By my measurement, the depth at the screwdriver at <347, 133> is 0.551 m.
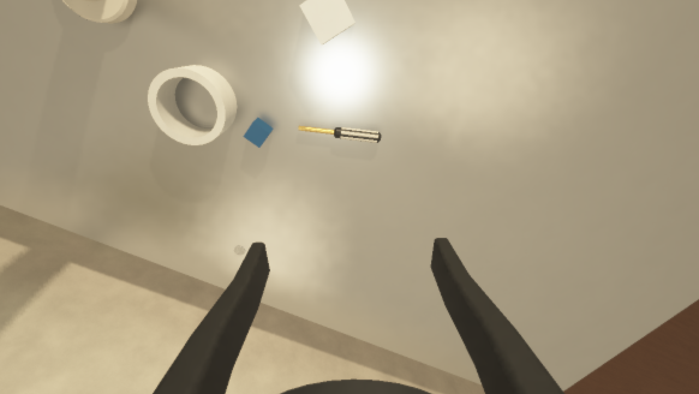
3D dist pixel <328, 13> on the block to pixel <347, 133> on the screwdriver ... 0.194 m
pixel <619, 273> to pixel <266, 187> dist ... 0.859 m
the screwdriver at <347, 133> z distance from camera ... 0.551 m
